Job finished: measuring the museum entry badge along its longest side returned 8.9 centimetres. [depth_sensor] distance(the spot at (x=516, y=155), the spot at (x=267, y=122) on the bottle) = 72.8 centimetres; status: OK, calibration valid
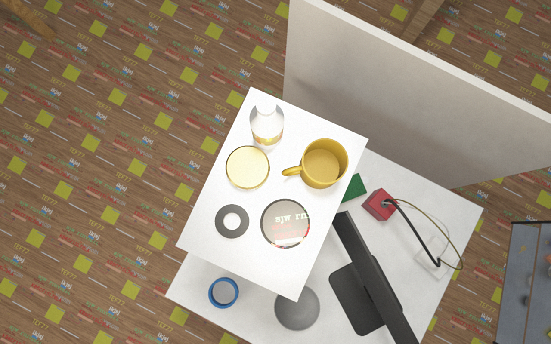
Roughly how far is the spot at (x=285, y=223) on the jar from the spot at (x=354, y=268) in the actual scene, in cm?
63.4

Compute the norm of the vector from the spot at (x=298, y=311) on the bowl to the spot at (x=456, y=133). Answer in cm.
58.2

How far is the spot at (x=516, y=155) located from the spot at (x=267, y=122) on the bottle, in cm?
72.8

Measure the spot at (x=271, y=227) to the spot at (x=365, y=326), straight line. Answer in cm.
68.5

